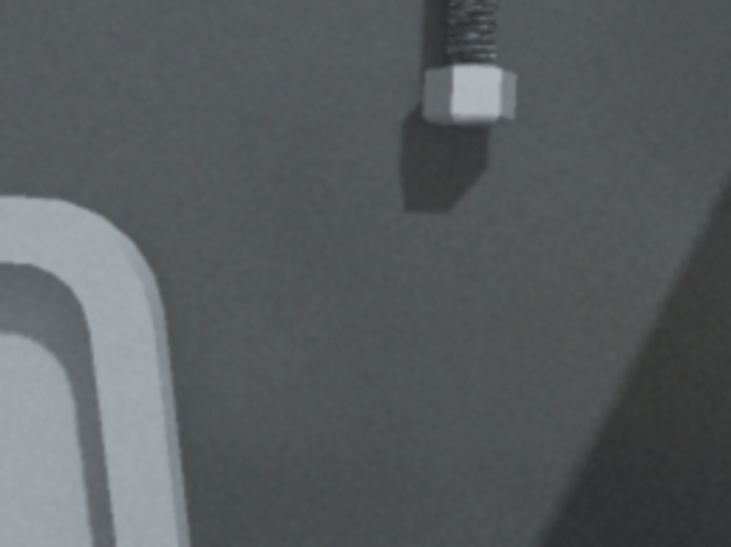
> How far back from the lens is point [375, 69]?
130 millimetres
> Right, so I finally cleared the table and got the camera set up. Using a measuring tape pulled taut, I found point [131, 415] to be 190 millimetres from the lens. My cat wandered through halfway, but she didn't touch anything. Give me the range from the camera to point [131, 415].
190 millimetres
